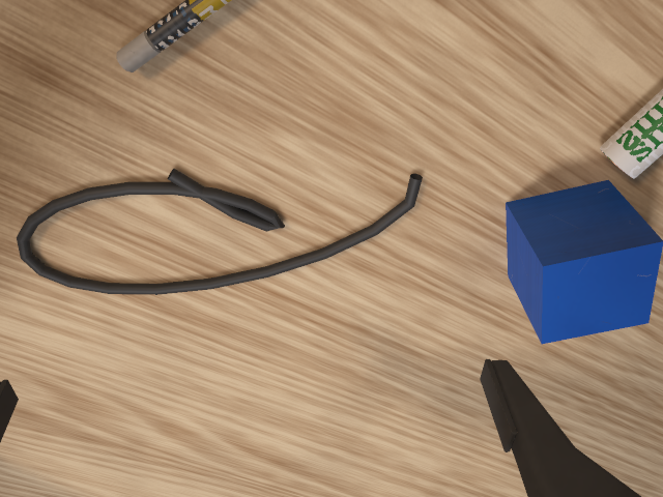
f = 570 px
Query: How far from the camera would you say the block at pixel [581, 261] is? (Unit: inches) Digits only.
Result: 8.5
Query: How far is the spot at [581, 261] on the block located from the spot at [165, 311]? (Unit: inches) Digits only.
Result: 7.3
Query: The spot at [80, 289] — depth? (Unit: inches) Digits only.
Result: 10.3
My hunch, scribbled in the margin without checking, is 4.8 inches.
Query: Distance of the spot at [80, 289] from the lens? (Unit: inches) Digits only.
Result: 10.3
